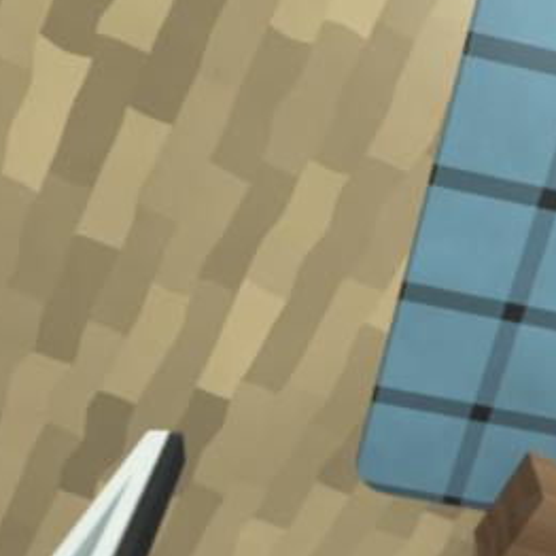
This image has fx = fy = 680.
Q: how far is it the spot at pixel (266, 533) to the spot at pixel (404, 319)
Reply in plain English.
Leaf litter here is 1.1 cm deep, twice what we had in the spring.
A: A straight line from the spot at pixel (266, 533) to the spot at pixel (404, 319) would be 11.2 cm long.
